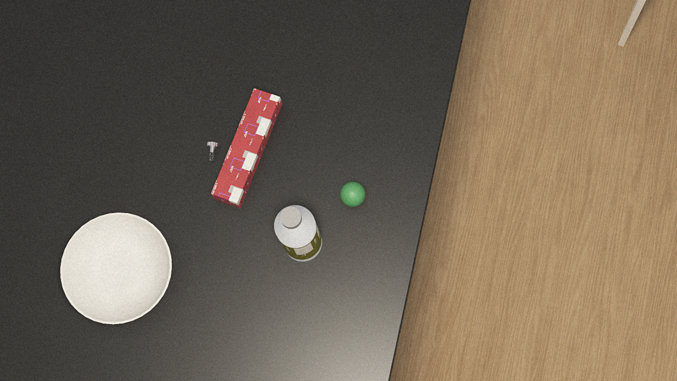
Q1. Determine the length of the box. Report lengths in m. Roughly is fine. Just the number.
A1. 0.2

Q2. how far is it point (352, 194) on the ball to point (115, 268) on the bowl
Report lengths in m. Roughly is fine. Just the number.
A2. 0.4

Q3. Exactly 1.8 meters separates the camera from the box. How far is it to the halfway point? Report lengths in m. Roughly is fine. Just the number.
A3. 0.9

